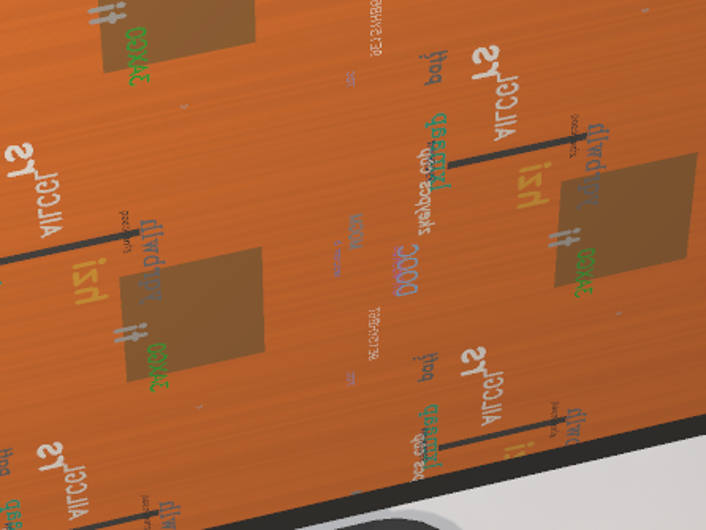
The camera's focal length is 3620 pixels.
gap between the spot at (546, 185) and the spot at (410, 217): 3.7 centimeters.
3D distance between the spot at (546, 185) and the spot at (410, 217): 3.7 centimeters
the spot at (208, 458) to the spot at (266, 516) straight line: 3.7 centimeters
